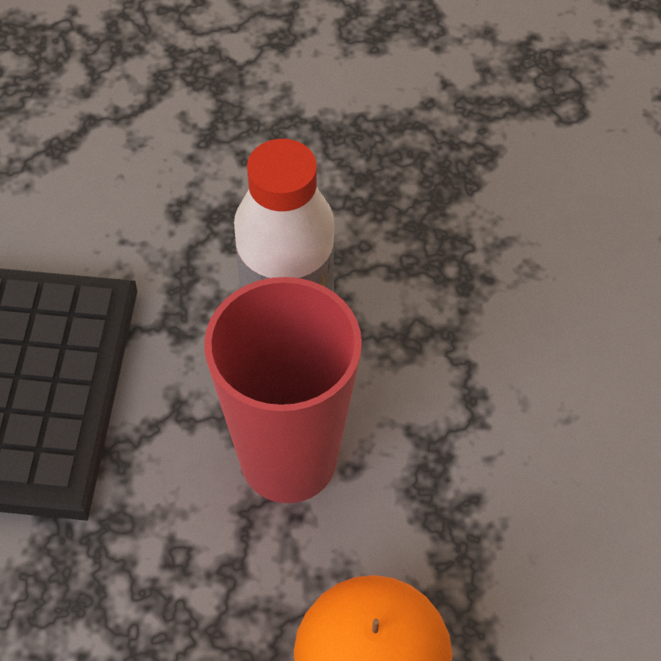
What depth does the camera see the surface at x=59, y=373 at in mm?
684 millimetres

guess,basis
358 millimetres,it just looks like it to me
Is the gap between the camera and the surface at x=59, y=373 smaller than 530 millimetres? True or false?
False

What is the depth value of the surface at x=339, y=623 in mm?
570 millimetres

